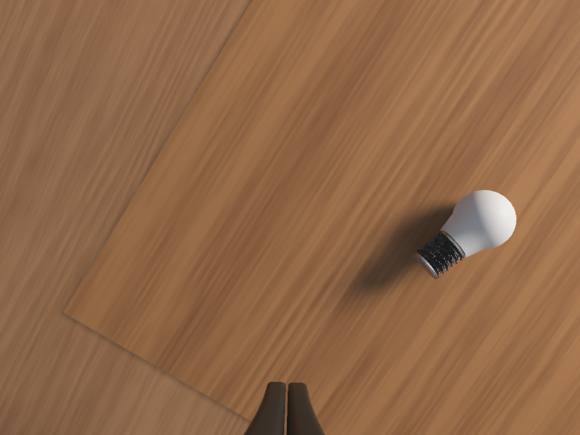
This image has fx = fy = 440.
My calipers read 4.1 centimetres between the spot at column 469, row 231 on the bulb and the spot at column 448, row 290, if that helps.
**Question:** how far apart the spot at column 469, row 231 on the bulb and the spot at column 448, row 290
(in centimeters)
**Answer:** 4.1 centimetres

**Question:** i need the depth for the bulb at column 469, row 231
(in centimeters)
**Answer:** 19.9 centimetres

